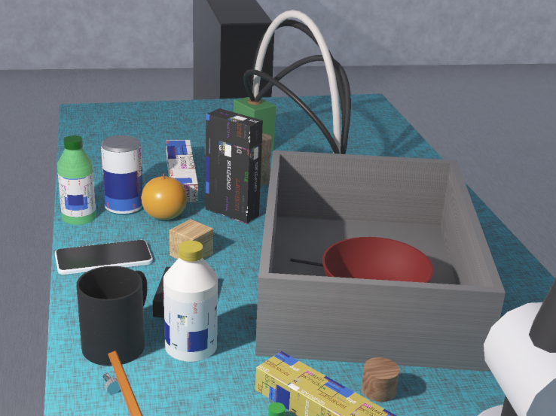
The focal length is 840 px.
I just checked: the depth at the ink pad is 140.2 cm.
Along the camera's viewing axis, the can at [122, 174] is 137.6 cm out.
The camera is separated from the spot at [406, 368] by 107.6 cm.
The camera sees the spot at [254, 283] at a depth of 124 cm.
